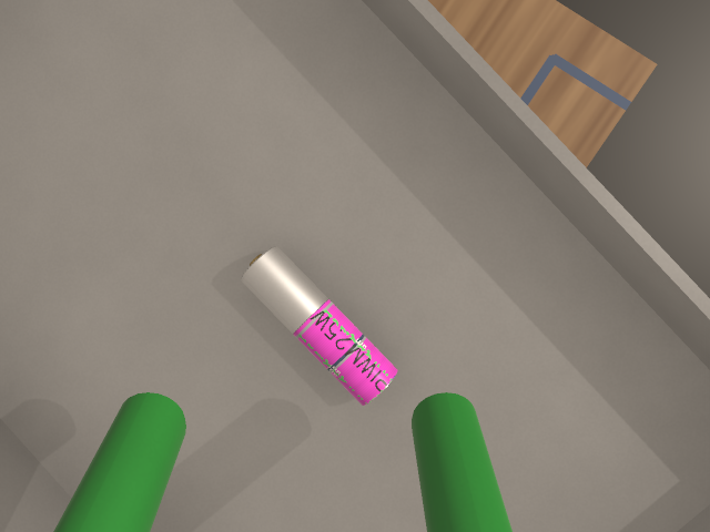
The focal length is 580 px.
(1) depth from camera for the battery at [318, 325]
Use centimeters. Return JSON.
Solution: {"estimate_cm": 15.7}
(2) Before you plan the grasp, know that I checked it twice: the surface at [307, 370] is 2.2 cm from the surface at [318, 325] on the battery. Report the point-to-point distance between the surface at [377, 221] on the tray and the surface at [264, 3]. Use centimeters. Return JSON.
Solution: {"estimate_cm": 7.3}
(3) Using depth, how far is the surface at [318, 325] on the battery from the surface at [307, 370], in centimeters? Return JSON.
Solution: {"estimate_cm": 2.2}
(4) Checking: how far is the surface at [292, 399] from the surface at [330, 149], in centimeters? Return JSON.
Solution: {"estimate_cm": 7.6}
